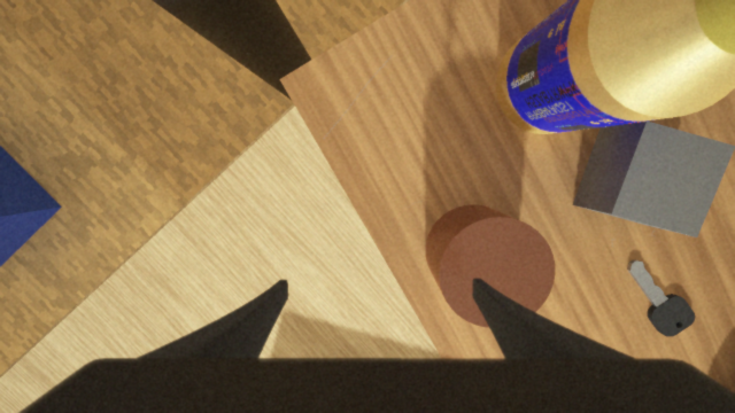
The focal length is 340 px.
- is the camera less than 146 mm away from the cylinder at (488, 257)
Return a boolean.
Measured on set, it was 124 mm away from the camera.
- True
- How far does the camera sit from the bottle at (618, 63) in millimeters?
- About 81 mm.
